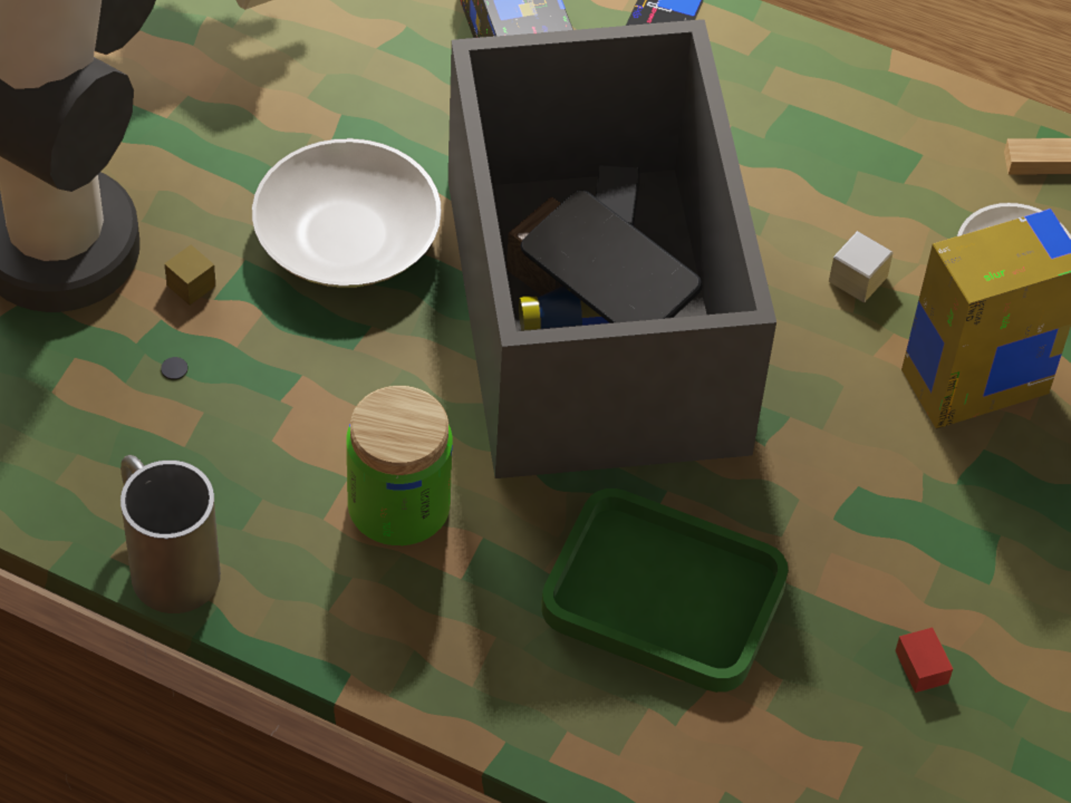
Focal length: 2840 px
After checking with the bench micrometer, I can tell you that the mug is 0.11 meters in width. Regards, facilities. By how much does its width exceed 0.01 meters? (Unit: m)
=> Going by the figure you gave, it's 0.1 meters.
